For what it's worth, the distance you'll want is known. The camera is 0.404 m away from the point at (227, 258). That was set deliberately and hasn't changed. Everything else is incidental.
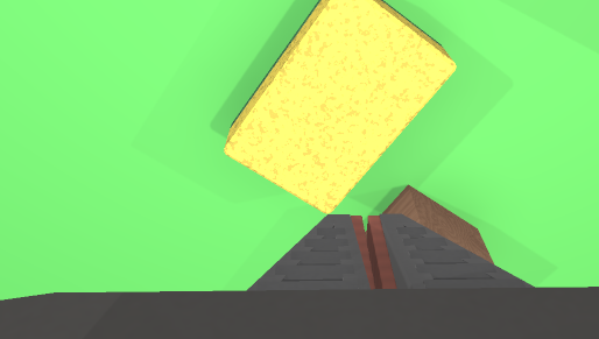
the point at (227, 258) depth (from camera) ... 0.404 m
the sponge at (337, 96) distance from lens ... 0.302 m
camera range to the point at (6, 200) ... 0.382 m
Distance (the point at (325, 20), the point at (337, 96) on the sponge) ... 0.042 m
